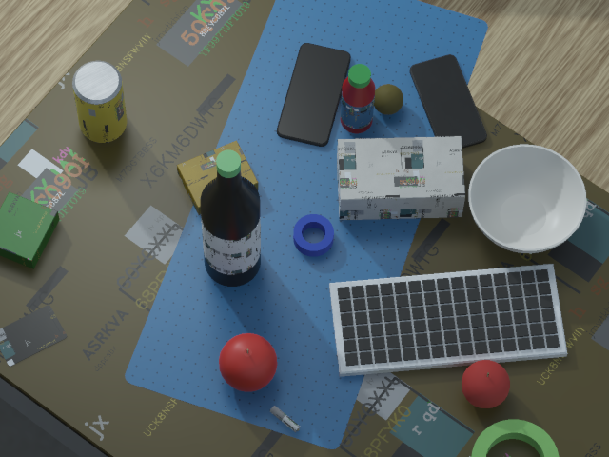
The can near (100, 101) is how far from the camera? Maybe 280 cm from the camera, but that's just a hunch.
298 cm.
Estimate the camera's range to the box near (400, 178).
300 cm.
